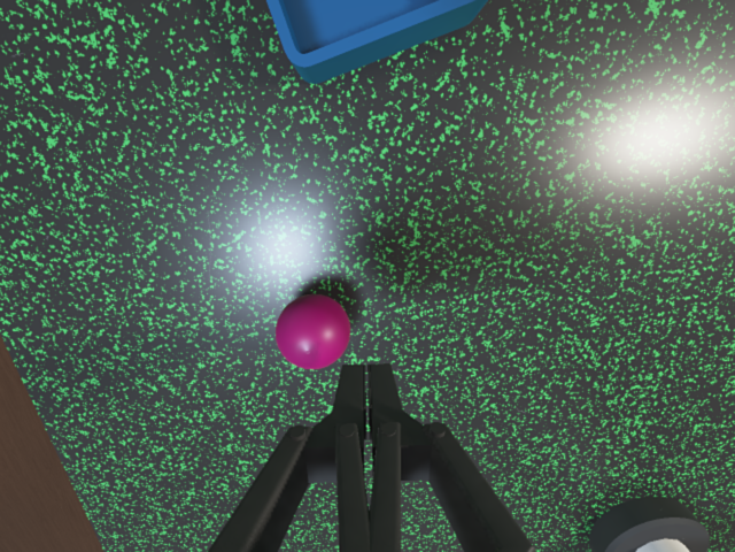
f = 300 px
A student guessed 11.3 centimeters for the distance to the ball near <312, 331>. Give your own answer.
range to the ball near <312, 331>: 15.5 centimeters
